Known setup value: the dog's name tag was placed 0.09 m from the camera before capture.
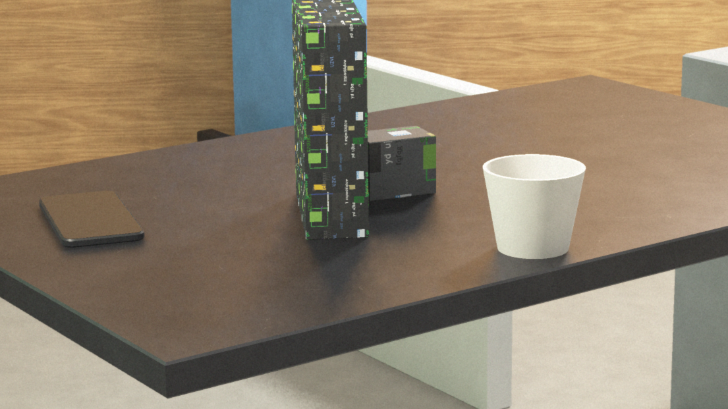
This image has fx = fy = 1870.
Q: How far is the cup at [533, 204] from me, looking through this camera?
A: 1.64 m.
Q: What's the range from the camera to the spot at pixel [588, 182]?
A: 1.92 m.
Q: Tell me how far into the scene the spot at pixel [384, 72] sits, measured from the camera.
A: 3.52 m.
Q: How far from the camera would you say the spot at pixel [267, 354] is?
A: 1.48 m.
